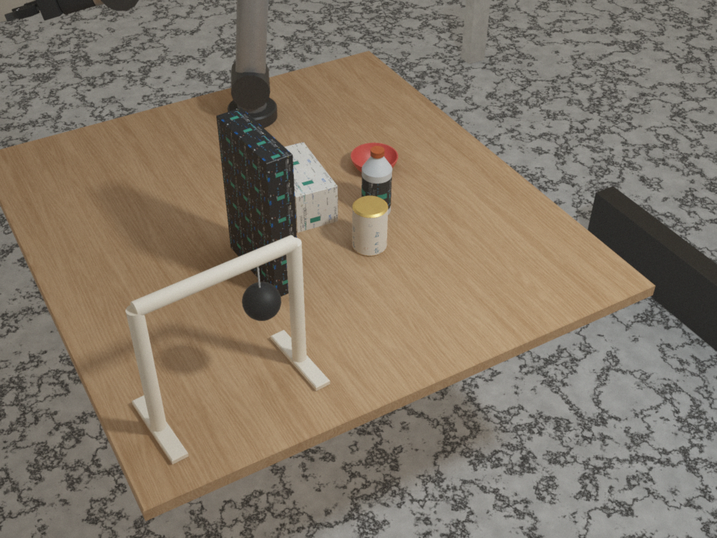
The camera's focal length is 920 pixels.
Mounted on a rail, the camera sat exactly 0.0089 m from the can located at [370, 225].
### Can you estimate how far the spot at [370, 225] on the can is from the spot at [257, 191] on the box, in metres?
Approximately 0.28 m.

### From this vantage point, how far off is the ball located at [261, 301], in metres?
1.52 m from the camera.

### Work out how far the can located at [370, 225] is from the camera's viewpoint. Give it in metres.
About 1.88 m, going by the photo. Is 0.0089 m a typo?

